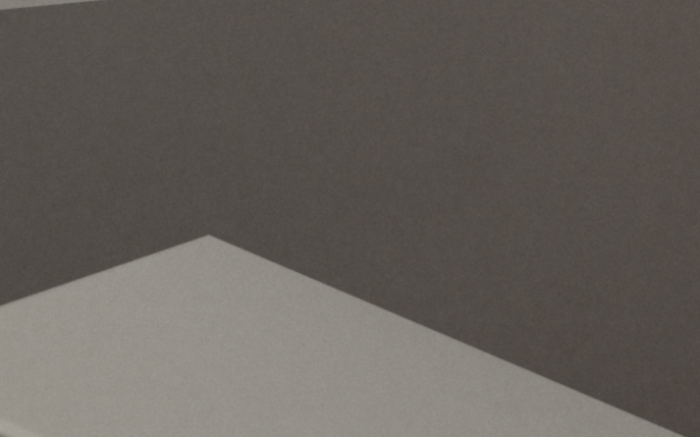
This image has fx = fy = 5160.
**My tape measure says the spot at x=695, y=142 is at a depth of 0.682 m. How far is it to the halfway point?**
0.341 m

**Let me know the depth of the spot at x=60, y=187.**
0.653 m

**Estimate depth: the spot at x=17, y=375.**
0.479 m

